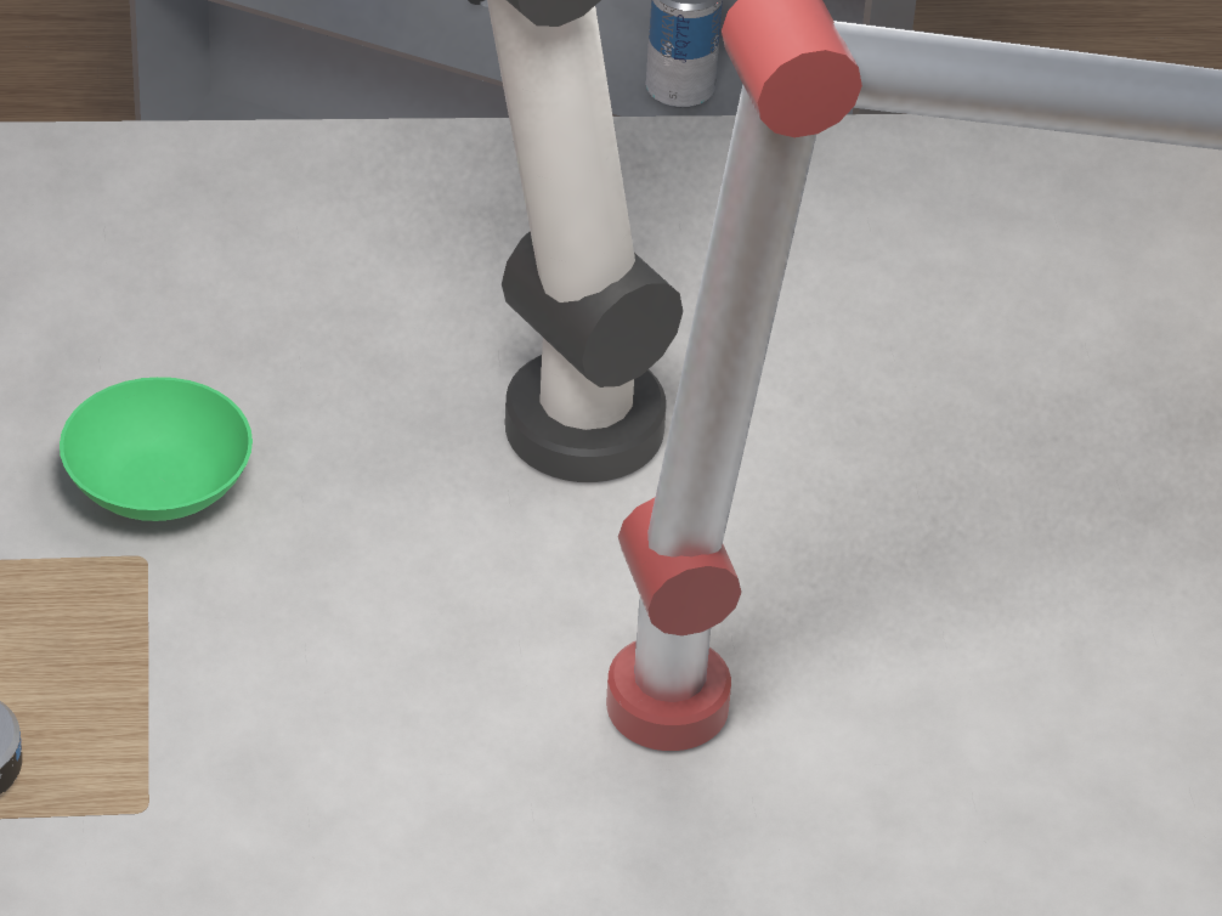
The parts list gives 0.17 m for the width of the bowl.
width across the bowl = 0.17 m
